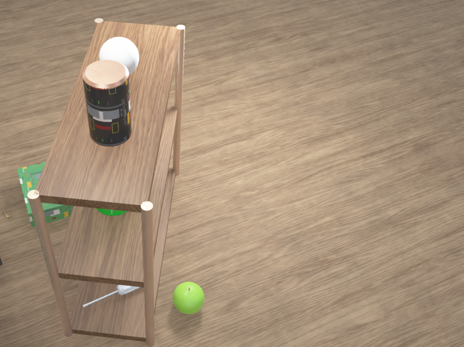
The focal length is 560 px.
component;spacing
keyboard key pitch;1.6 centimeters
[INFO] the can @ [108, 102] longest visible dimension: 13.1 centimeters
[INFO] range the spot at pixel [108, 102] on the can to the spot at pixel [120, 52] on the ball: 17 centimeters
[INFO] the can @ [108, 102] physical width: 6.4 centimeters
